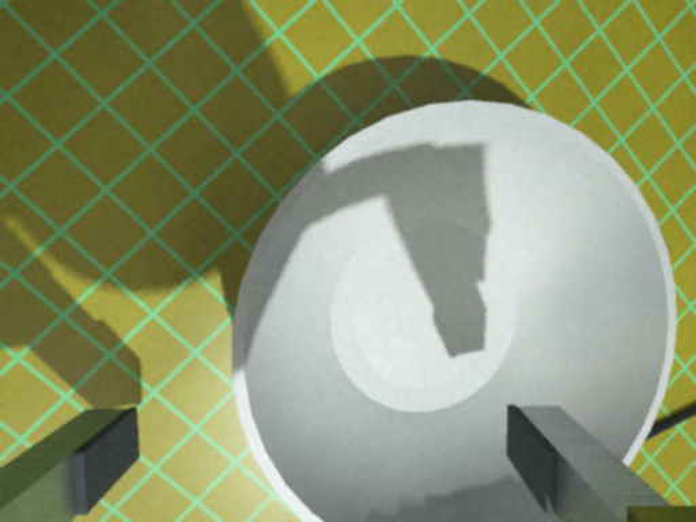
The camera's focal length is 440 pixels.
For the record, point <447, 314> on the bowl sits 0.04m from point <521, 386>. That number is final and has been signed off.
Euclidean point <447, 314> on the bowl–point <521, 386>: 0.04m.
